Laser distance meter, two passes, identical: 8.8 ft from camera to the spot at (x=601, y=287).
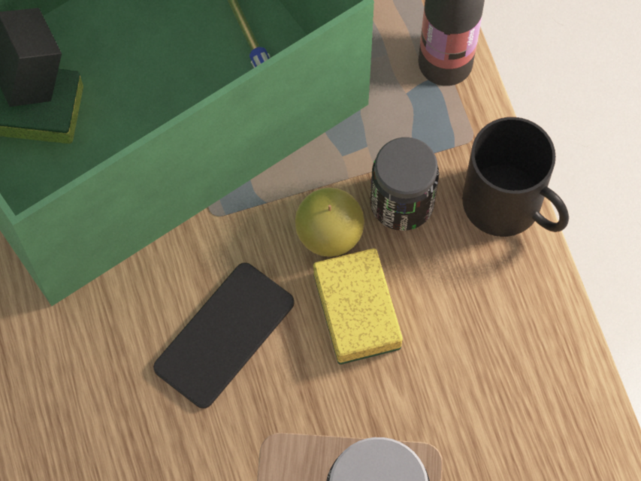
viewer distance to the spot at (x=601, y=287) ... 8.8 ft
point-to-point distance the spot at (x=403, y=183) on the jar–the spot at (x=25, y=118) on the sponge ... 1.5 ft
